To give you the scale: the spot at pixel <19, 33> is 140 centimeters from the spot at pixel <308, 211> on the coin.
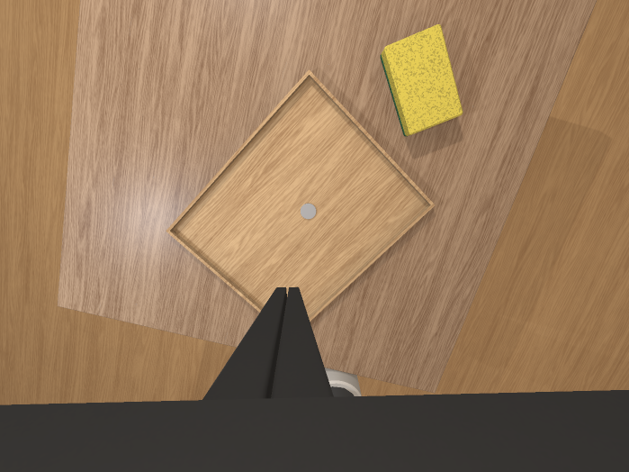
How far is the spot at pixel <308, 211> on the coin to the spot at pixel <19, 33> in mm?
I'll go with the given 1400 mm.

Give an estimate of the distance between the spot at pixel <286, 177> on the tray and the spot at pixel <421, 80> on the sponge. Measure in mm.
It comes to 230 mm.

